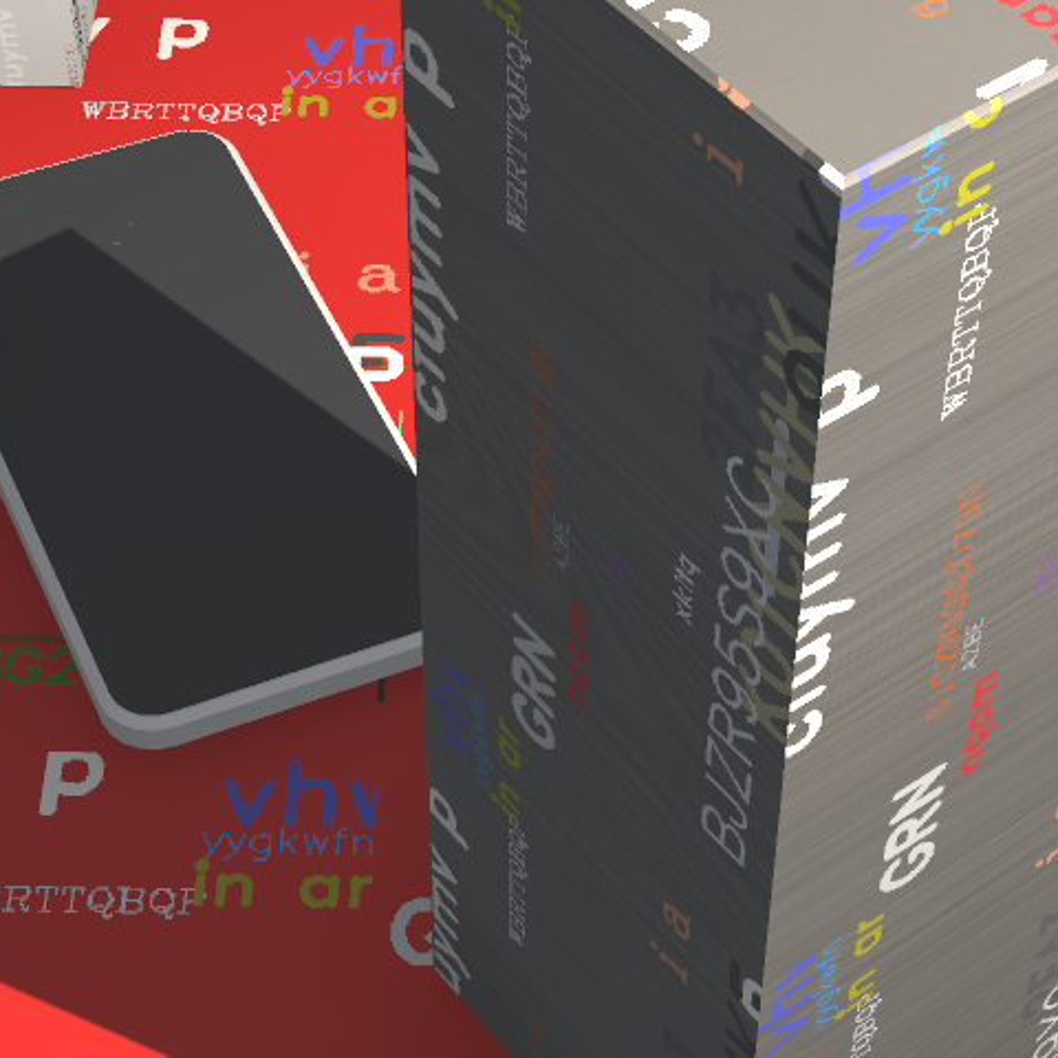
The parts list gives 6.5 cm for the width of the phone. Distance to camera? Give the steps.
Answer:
Physical size ≈ 6.5 cm (as stated)
Endpoints: (8, 506), (352, 352)
Size in pixels = √((352 − 8)² + (506 − 352)²) = 377 px
Focal length ≈ 3100 px
Distance from the camera = focal length × physical size / size in pixels = 3100 × 6.5 / 377 = 53.4 cm
